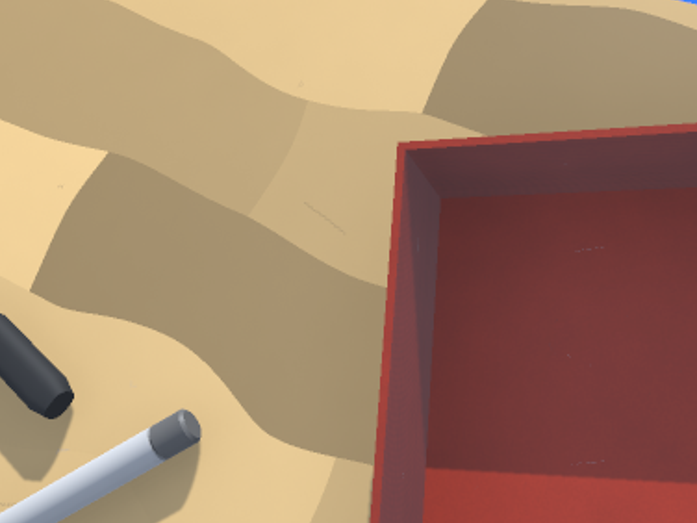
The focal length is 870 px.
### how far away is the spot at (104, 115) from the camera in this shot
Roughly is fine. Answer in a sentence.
That's 31 cm.

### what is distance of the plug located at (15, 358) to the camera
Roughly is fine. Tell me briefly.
Around 27 cm.

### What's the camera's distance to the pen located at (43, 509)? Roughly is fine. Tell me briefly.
Maybe 26 cm.

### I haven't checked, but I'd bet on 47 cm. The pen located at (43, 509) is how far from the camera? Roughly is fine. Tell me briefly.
About 26 cm.

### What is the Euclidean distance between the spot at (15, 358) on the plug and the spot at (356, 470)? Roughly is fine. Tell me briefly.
Just about 11 cm.

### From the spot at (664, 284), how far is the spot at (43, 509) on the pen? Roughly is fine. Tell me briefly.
Around 18 cm, point to point.

